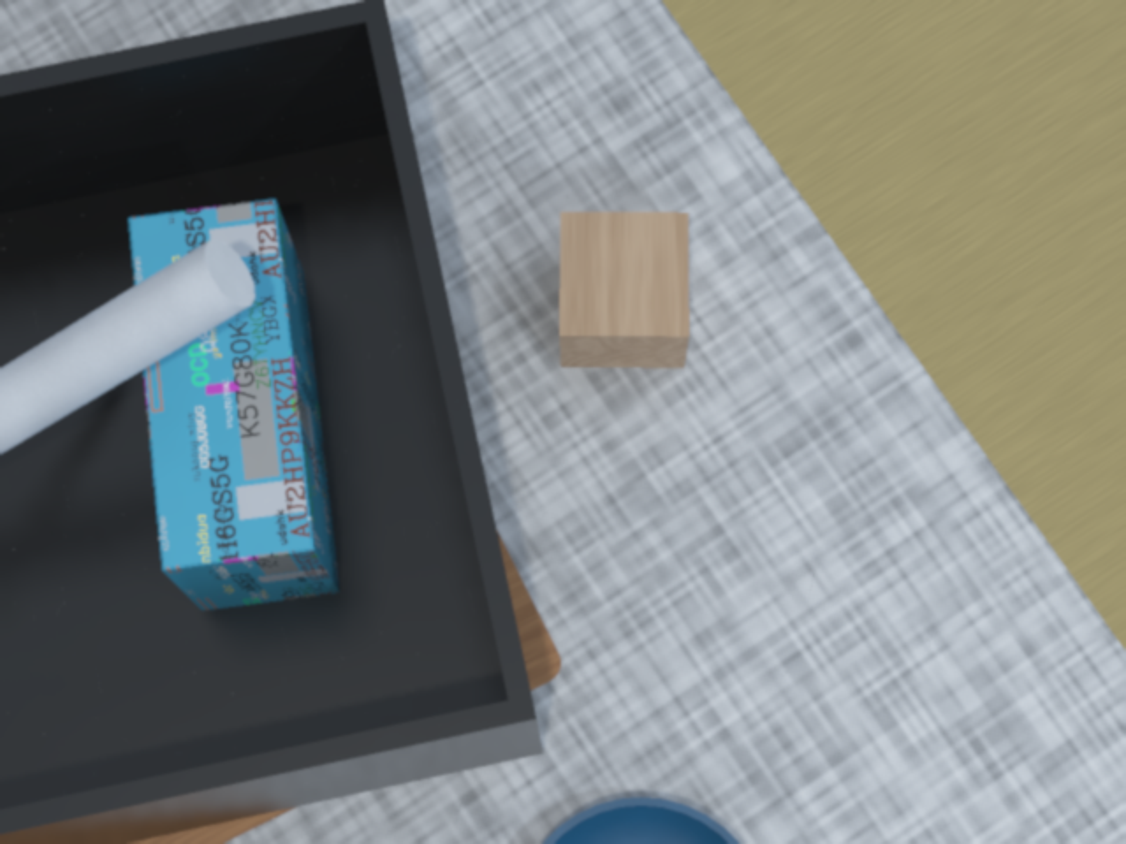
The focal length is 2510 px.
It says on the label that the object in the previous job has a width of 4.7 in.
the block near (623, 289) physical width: 1.9 in.
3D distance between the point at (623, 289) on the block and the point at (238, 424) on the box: 6.2 in.
